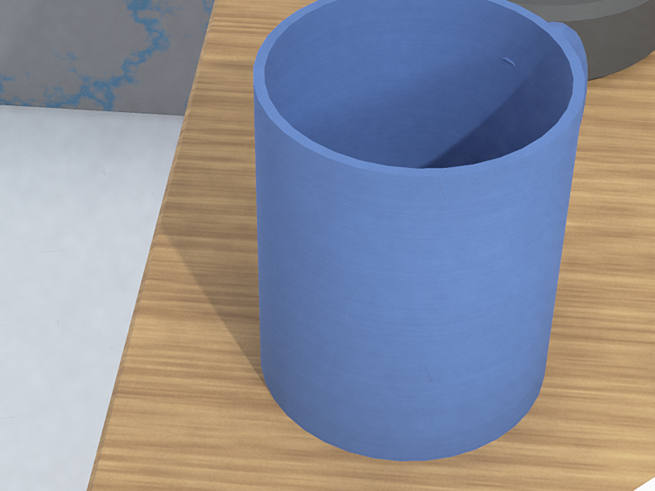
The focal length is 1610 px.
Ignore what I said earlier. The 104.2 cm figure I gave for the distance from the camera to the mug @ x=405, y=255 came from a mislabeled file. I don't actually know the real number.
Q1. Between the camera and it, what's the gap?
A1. 41.3 cm.

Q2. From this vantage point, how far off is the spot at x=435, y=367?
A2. 44 cm.

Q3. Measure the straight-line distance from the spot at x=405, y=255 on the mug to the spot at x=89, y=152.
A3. 134.7 cm.

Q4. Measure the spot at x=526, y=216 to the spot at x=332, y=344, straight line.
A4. 6.6 cm.

